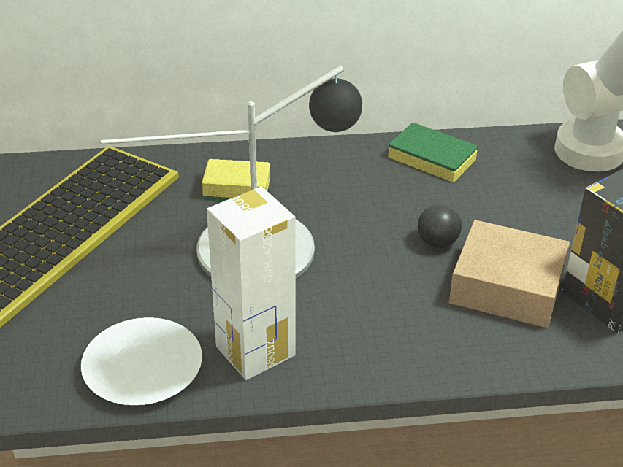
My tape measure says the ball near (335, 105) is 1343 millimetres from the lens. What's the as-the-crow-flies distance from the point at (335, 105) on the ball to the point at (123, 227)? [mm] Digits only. 398
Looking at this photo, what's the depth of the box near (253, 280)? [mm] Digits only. 1197
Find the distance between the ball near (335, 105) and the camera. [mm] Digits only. 1343
